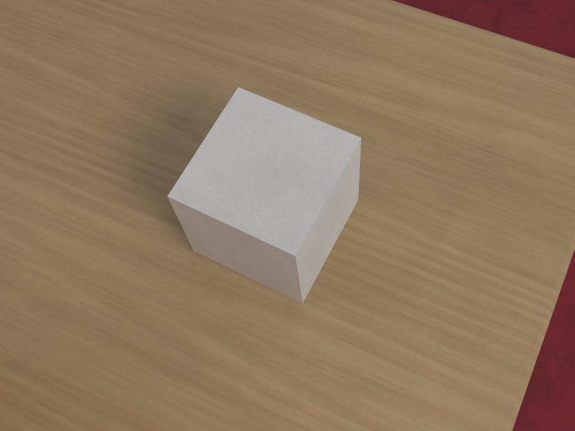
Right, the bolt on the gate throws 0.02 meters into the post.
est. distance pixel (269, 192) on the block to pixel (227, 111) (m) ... 0.03
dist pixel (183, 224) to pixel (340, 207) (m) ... 0.05
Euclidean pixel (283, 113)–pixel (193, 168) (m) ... 0.03
